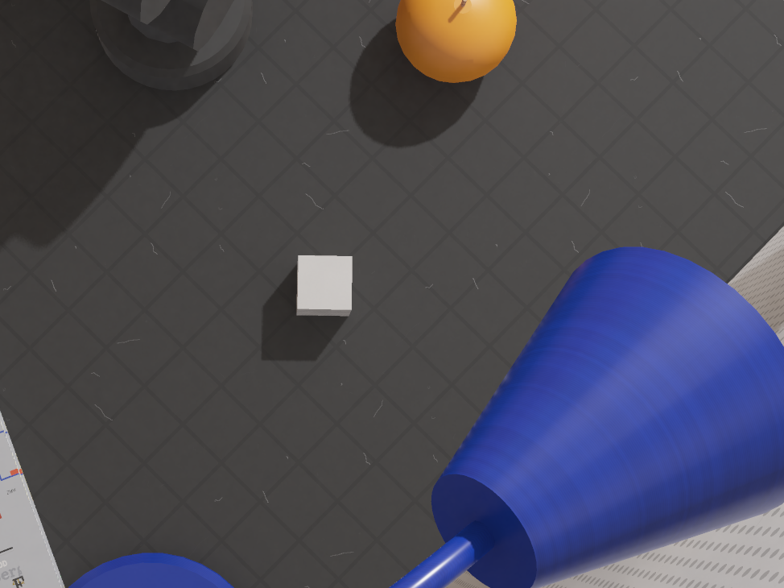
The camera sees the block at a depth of 86.1 centimetres.
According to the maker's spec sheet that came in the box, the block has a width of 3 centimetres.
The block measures 3 centimetres across.
